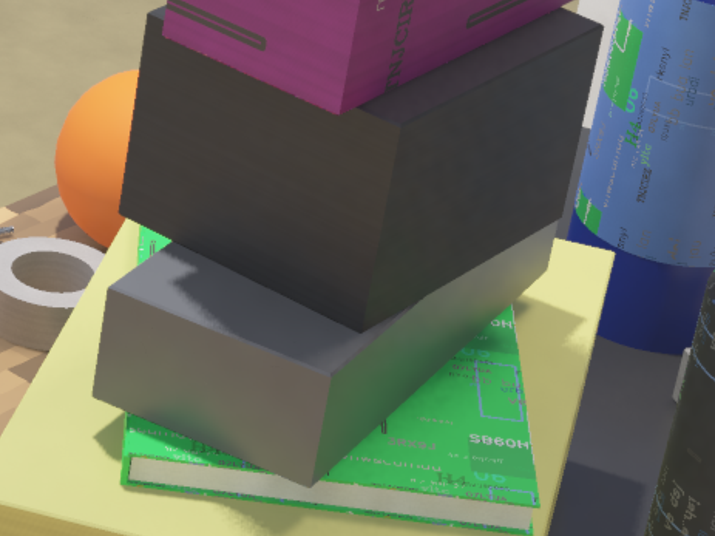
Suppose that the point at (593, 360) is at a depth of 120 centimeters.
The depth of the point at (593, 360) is 120 centimeters.
